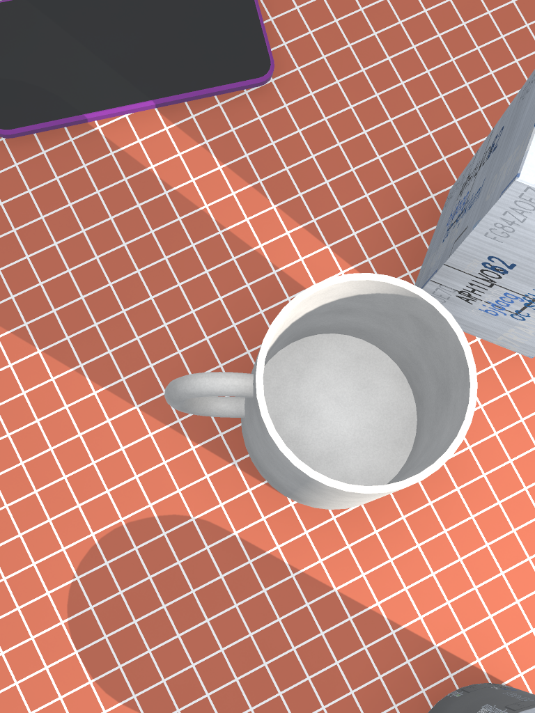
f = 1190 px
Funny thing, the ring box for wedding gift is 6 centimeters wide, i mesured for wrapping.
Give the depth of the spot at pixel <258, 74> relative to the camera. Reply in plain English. The scene depth at the spot at pixel <258, 74> is 61 centimeters.
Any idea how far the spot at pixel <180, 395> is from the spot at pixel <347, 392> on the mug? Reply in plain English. The spot at pixel <347, 392> on the mug and the spot at pixel <180, 395> are 12 centimeters apart.
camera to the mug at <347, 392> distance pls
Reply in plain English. The camera sees the mug at <347, 392> at a depth of 58 centimeters.
